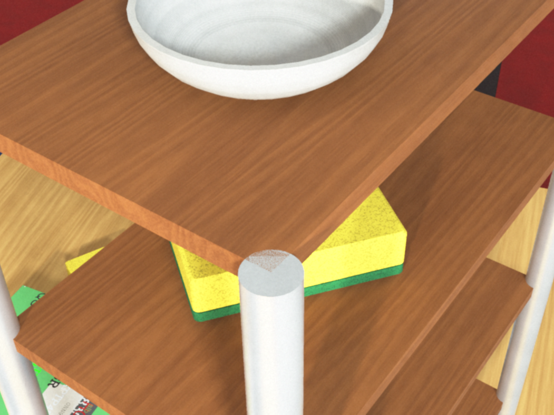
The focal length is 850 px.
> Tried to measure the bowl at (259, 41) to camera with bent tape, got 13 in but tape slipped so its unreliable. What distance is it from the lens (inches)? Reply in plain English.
The bowl at (259, 41) sits about 13.4 in away.
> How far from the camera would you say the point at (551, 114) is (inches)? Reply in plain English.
114.6 in or so.
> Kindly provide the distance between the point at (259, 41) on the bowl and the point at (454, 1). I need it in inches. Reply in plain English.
roughly 3.7 in
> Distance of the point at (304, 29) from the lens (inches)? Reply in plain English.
Looks like 13.7 in.
